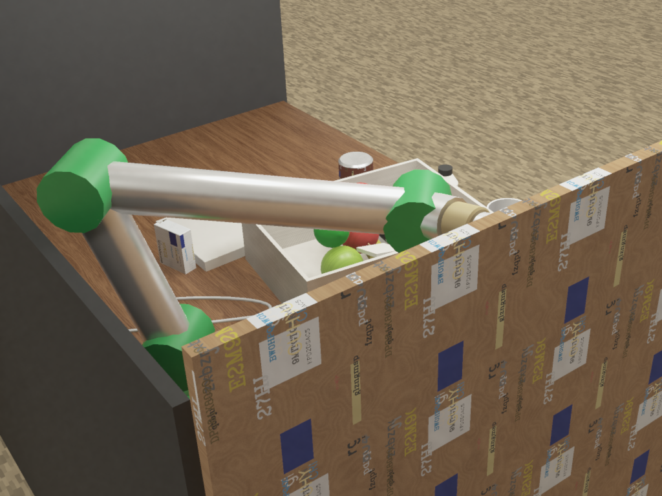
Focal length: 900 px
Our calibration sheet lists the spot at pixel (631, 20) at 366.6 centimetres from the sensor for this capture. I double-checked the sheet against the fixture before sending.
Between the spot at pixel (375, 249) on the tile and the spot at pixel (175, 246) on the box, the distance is 28.1 centimetres.
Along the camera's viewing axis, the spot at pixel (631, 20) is 366.6 centimetres out.
